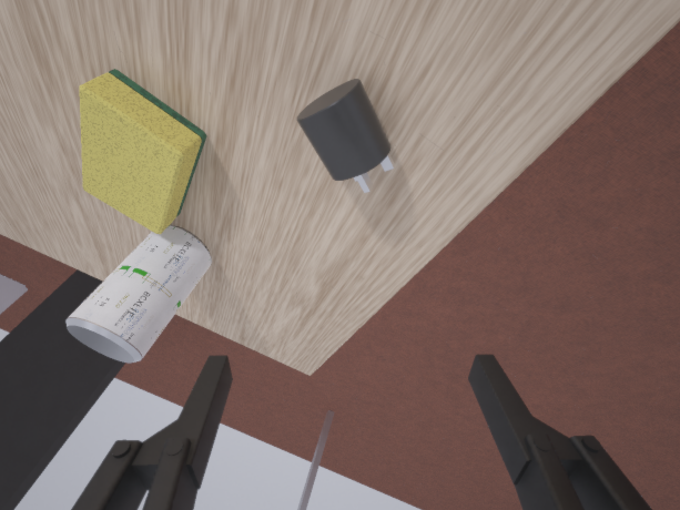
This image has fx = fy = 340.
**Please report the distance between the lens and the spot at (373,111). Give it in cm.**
18.5 cm

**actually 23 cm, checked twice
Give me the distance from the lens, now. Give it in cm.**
23 cm

